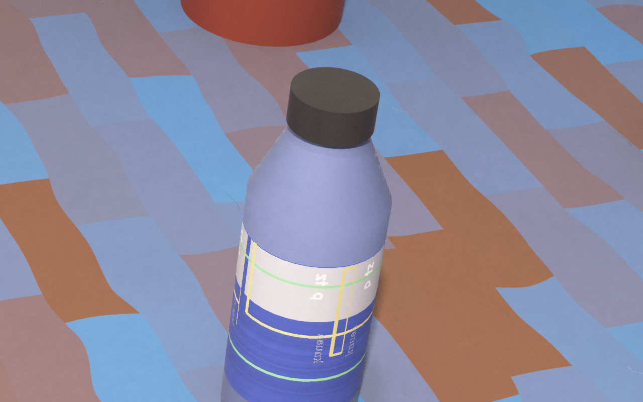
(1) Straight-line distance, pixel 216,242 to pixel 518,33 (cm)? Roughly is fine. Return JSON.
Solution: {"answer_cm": 26}
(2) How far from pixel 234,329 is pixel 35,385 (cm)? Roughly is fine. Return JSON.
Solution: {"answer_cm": 8}
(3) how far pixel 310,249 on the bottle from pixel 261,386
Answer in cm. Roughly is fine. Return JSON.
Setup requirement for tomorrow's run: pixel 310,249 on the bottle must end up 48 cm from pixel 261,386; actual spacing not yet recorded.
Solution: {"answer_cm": 6}
